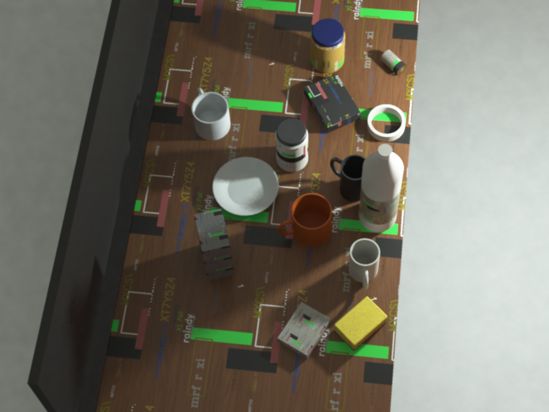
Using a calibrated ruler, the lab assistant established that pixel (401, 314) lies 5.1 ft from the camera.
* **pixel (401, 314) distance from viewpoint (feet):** 5.1
